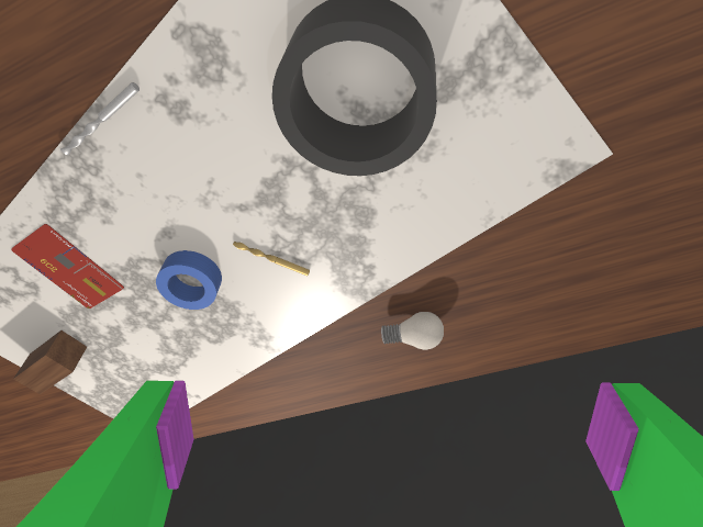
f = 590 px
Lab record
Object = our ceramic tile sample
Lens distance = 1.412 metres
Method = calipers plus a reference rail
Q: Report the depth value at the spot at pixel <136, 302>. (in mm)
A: It's roughly 546 millimeters from the lens.
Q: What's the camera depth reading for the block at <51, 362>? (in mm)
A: Somewhere near 564 millimeters.
